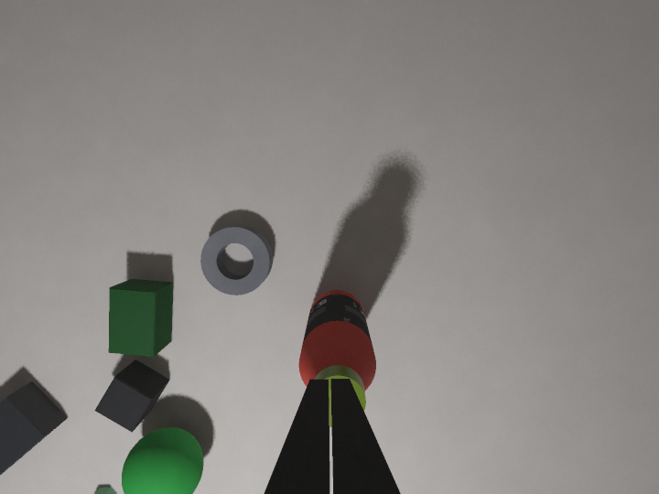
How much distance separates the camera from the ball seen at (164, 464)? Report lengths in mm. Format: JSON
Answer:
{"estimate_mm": 322}
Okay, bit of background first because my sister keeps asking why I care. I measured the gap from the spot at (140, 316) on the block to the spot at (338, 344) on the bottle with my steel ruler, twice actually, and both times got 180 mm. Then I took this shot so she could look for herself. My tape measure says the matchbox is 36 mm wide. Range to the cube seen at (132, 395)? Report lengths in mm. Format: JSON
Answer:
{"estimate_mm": 328}
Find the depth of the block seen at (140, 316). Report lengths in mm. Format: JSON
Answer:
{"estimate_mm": 320}
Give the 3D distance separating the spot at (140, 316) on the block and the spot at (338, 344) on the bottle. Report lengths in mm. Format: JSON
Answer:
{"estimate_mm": 180}
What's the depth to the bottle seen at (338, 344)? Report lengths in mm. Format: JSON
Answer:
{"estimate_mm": 236}
